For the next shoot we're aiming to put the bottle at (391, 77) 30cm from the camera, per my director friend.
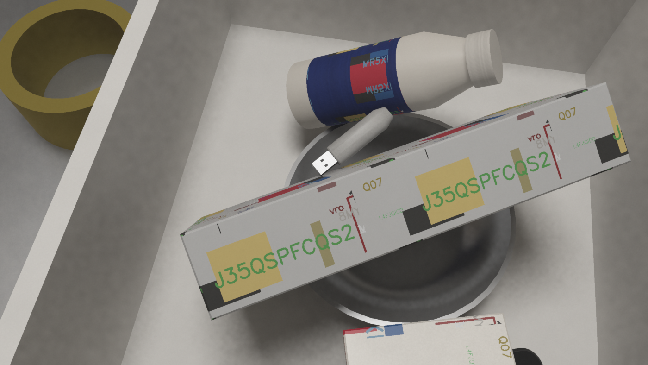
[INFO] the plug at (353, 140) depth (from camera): 30cm
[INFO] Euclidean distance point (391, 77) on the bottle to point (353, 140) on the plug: 4cm
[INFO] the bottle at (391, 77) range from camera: 31cm
